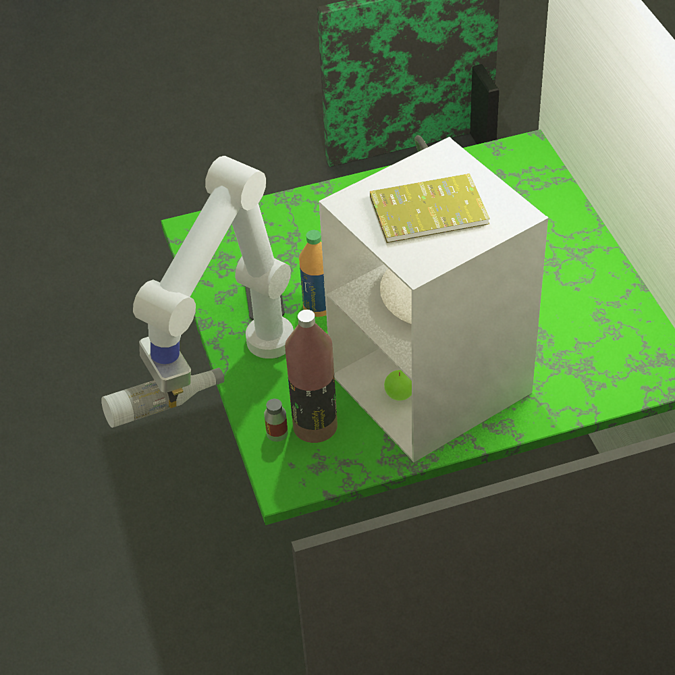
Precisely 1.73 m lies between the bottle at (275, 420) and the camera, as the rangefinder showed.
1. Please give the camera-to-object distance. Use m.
1.73 m
